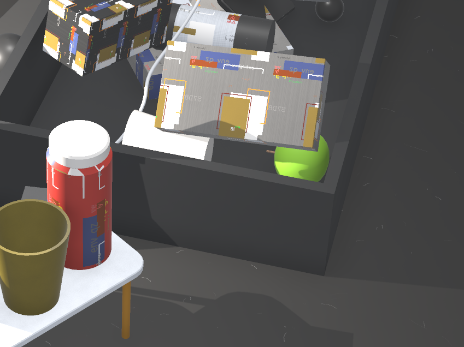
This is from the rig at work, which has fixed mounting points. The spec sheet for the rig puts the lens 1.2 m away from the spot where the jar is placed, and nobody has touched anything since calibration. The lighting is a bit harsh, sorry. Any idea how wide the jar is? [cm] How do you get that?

Depth ≈ 120.0 cm (given)
Endpoints: (47, 195), (111, 195)
Span in the image = 111 − 47 = 64 px
Focal length ≈ 1630 px
Actual span = depth × span in the image ÷ focal length = 120.0 × 64 ÷ 1630 = 4.7 cm
